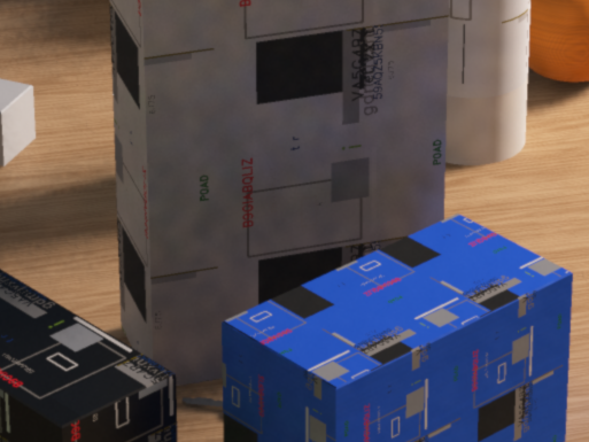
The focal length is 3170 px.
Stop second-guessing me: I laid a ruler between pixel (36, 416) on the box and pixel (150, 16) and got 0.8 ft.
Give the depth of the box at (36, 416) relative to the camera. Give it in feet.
About 5.7 ft.
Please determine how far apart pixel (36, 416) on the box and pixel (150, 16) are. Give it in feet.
0.8 ft.
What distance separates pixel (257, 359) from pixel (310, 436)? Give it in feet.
About 0.2 ft.
